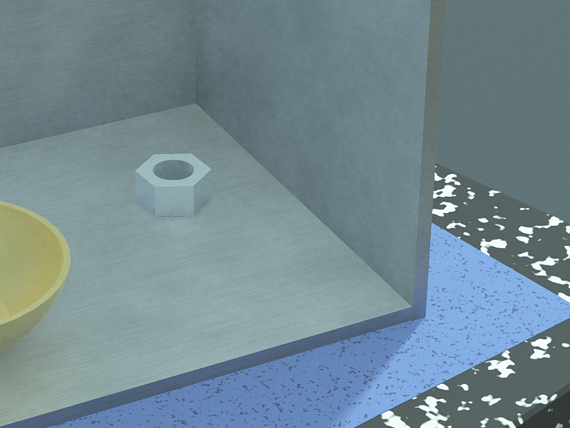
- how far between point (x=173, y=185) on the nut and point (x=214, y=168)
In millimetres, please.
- approx. 53 millimetres
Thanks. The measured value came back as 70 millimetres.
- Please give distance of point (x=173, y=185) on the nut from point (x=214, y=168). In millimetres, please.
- 70 millimetres
